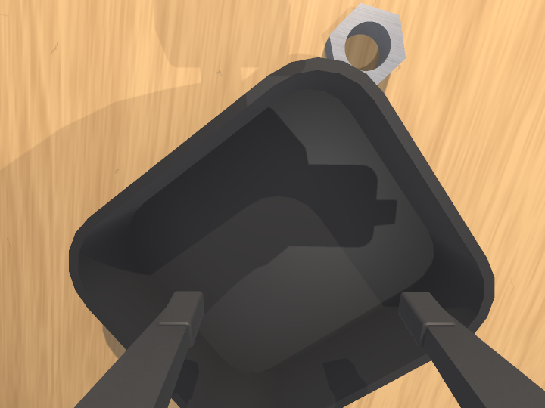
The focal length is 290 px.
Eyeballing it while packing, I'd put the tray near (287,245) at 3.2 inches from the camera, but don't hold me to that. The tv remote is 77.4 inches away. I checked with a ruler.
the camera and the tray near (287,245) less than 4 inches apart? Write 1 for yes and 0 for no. 0
